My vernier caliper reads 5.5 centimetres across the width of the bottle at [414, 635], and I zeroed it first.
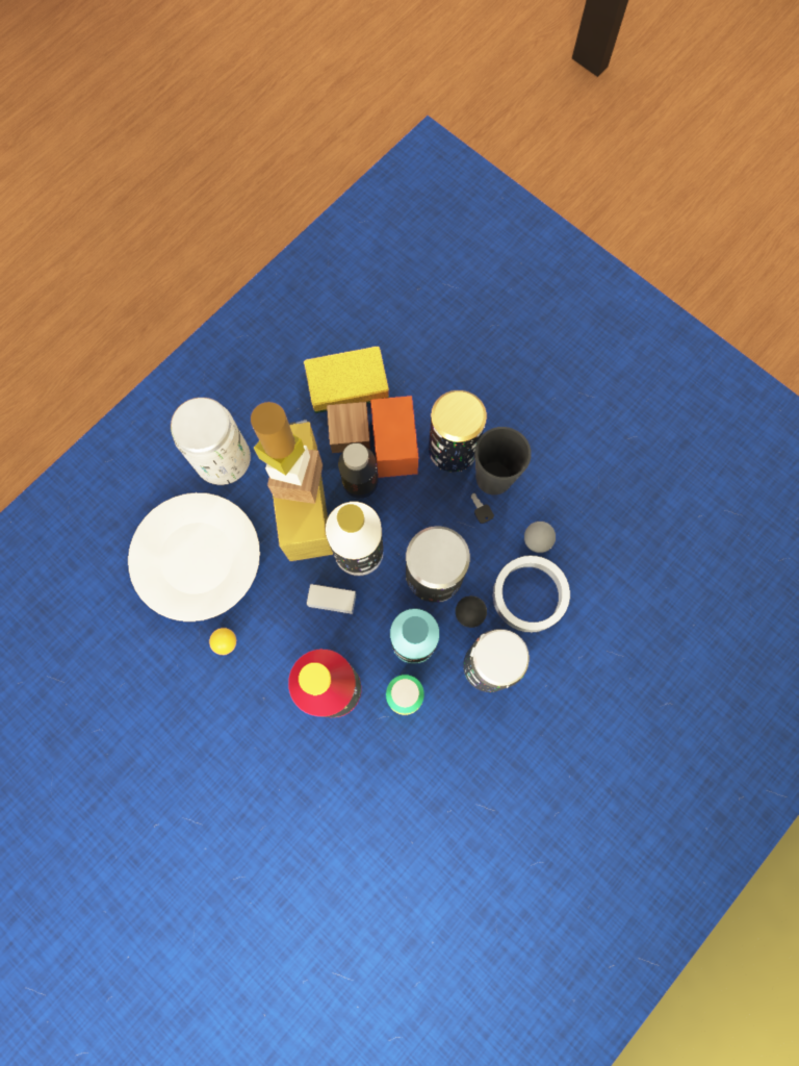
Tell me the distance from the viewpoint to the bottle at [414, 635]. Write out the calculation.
True size = 5.5 cm (from the question)
Endpoints: (390, 636), (438, 636)
Size in pixels = 438 - 390 = 48 px
Focal length ~ 770 px
Depth = focal length * true size / size in pixels = 770 * 5.5 / 48 = 88.2 cm
